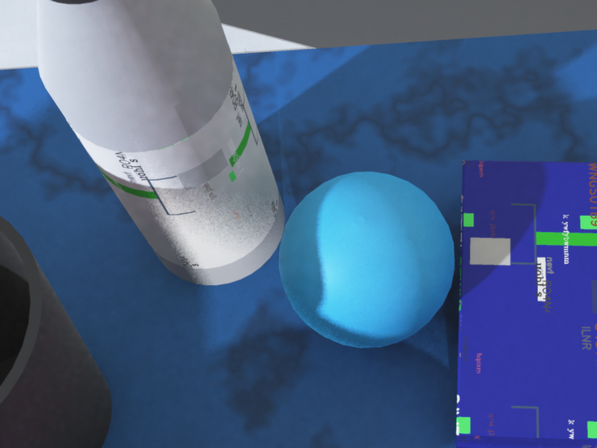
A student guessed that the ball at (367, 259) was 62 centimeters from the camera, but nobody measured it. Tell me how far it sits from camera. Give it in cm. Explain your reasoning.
Real size: about 5.4 cm
Endpoints: (279, 259), (454, 259)
Apparent size = 454 - 279 = 175 px
Focal length: about 990 px
Depth = focal length * real size / apparent size = 990 * 5.4 / 175 = 30.5 cm
